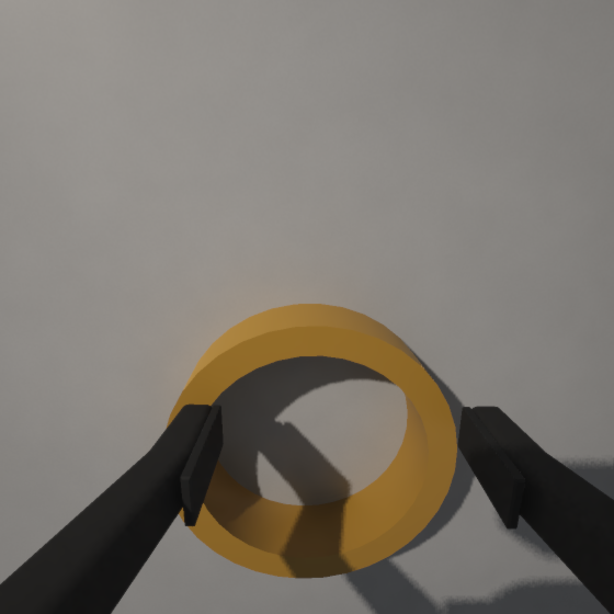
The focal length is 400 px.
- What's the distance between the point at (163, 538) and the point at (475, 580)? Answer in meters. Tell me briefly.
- I'd say 0.137 m.
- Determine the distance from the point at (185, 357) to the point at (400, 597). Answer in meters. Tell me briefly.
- About 0.145 m.
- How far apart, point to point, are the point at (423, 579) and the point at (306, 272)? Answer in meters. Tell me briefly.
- Somewhere around 0.147 m.
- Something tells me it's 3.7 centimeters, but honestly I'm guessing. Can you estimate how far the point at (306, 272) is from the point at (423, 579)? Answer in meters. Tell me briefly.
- It comes to 0.147 m.
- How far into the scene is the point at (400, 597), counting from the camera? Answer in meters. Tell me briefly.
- Looks like 0.178 m.
